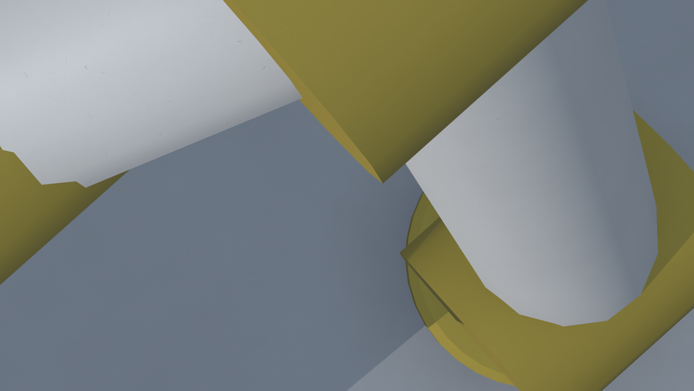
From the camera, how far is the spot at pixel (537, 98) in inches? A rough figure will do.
18 inches, roughly.
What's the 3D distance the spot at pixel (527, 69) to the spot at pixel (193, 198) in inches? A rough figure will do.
About 18 inches apart.
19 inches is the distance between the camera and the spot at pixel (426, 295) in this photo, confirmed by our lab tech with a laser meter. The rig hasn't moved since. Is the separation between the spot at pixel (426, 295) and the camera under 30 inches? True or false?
True
